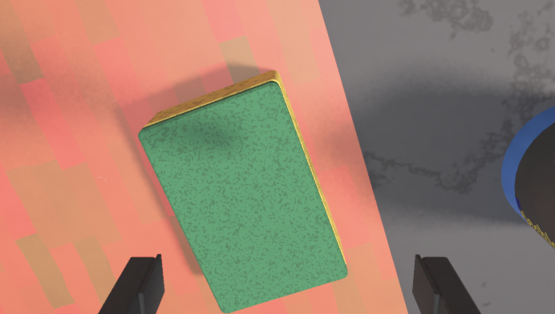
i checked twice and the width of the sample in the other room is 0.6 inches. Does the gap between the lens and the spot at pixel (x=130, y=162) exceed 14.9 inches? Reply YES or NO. NO.
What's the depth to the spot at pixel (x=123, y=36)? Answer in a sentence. The z-distance from the camera to the spot at pixel (x=123, y=36) is 8.9 inches.
